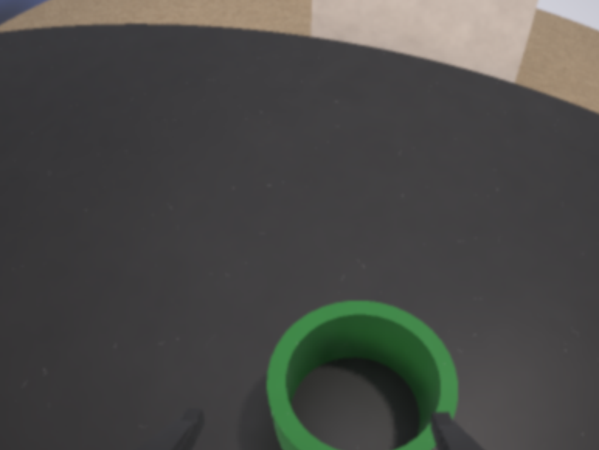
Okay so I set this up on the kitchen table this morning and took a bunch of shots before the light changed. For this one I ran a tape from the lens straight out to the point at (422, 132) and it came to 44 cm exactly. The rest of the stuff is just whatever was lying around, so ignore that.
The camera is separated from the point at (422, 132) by 44 cm.
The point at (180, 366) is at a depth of 25.3 cm.
